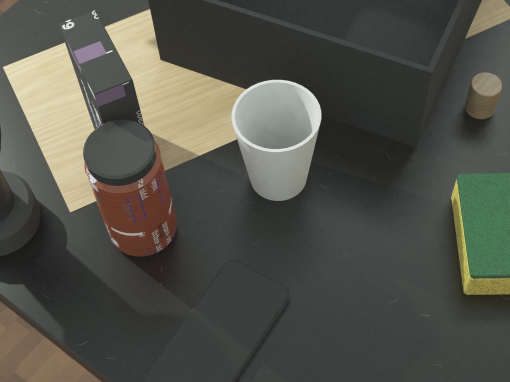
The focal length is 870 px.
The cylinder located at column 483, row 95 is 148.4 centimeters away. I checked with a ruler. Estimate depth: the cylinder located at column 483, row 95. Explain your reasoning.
Distance from the camera = 148.4 cm, as given
So the depth is 148.4 cm.
